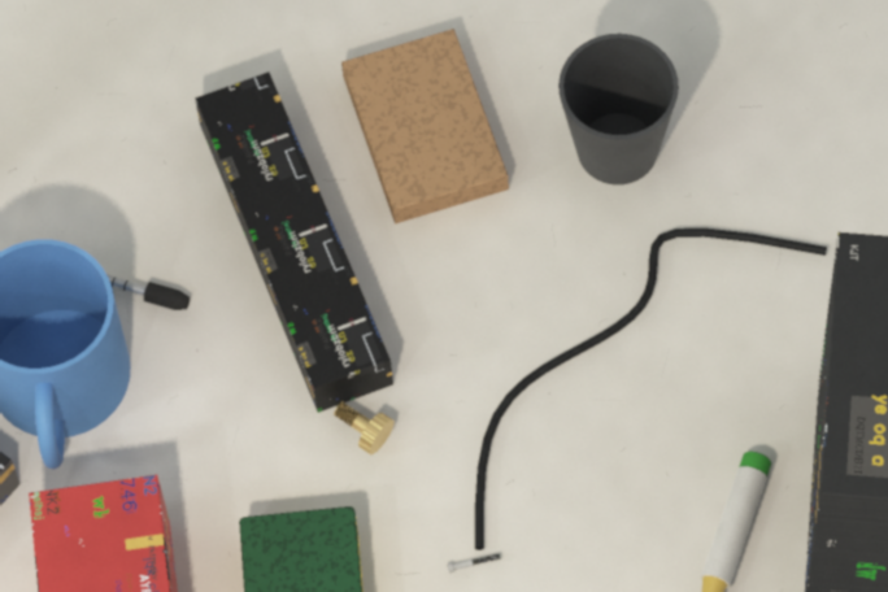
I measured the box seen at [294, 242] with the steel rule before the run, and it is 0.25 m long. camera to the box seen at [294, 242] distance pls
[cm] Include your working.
Actual size = 25.0 cm, as given
Endpoints: (231, 85), (358, 397)
Apparent size = √((358 − 231)² + (397 − 85)²) = 337 px
Focal length ≈ 3950 px
Depth = focal length × actual size / apparent size = 3950 × 25.0 / 337 = 293.0 cm
